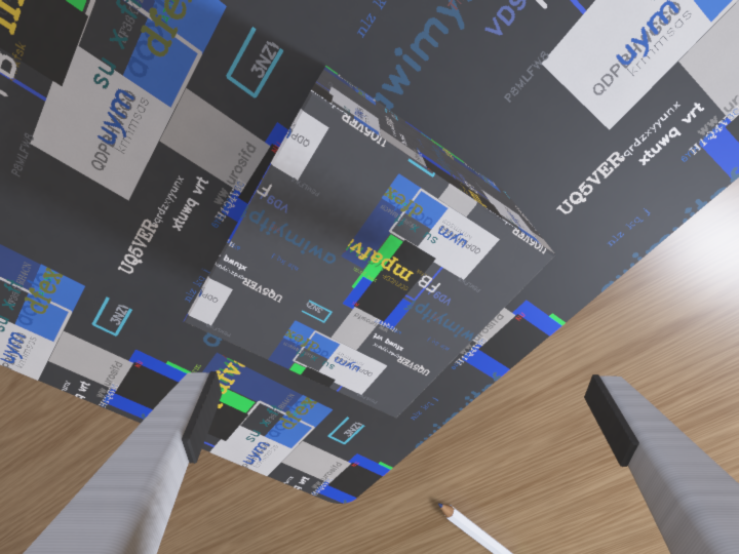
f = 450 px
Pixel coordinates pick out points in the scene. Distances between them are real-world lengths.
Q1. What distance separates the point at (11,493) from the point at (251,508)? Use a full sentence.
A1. The point at (11,493) and the point at (251,508) are 16.4cm apart.

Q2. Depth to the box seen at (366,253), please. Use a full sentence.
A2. Relative to the camera, the box seen at (366,253) sits at a depth of 14.6cm.

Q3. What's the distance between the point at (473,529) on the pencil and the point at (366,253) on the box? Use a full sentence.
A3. As the crow flies, the point at (473,529) on the pencil to the point at (366,253) on the box is 27.7cm.

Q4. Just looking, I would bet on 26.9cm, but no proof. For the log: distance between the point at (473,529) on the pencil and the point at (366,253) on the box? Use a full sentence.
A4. Between the point at (473,529) on the pencil and the point at (366,253) on the box, the distance is 27.7cm.

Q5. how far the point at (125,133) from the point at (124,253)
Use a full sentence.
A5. From the point at (125,133) to the point at (124,253) it is 5.9cm.

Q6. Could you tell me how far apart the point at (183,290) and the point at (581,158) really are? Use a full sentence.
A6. Between the point at (183,290) and the point at (581,158), the distance is 19.9cm.

